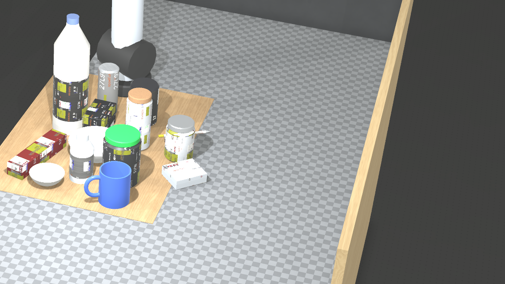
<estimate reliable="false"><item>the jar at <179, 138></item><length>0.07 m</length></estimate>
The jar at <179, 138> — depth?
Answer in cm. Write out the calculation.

Real span ≈ 11.4 cm
Opposite edges: (177, 161), (181, 114)
Apparent span = √((181 - 177)² + (161 - 114)²) = 47 px
Focal length ≈ 1230 px
Distance = focal length × real span / apparent span = 1230 × 11.4 / 47 = 298.3 cm
